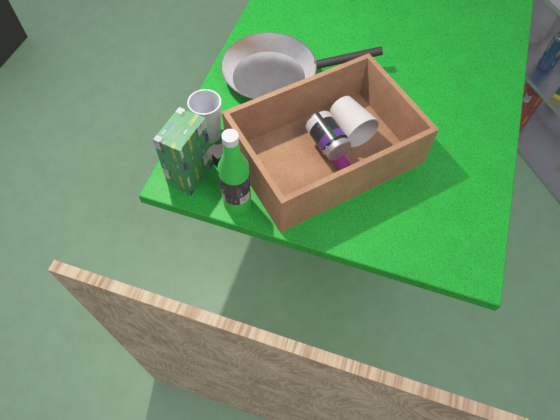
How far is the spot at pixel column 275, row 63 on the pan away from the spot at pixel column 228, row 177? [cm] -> ~48 cm
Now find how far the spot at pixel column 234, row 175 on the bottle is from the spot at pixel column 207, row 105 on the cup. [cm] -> ~27 cm
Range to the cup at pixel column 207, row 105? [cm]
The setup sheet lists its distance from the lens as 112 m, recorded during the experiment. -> 112 m can't be right. It looks like about 112 cm.
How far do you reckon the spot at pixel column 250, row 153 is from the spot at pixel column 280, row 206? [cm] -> ~13 cm
